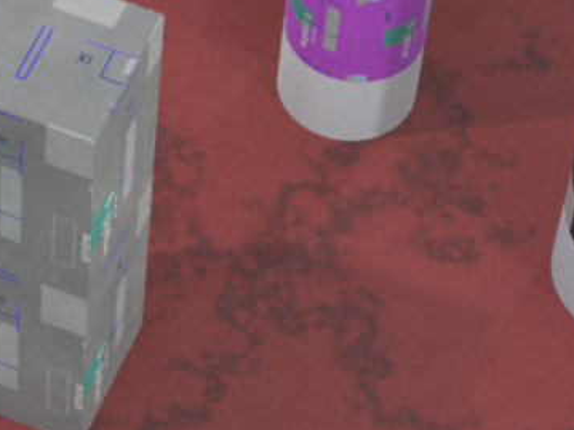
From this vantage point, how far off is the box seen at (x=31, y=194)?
121.6 centimeters
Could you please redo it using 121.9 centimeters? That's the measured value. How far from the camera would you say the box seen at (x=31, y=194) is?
121.9 centimeters
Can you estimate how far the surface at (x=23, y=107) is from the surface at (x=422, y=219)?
28 centimeters
